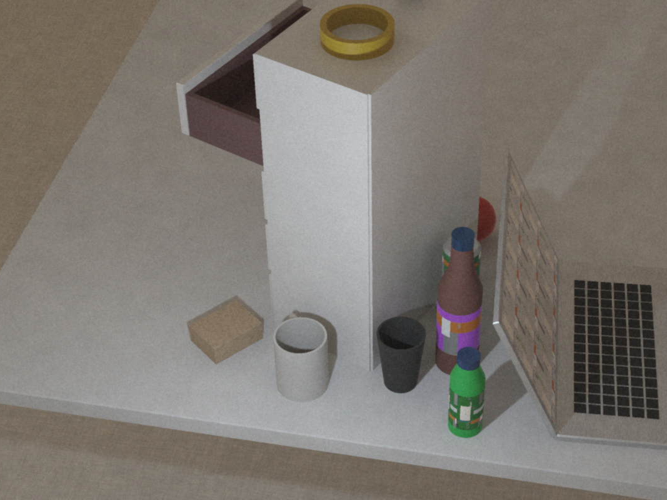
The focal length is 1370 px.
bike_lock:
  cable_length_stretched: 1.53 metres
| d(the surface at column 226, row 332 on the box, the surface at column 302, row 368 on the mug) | 0.16 metres |
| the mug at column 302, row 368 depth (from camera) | 1.83 metres |
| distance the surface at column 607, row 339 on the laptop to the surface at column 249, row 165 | 0.68 metres |
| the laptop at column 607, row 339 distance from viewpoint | 1.93 metres |
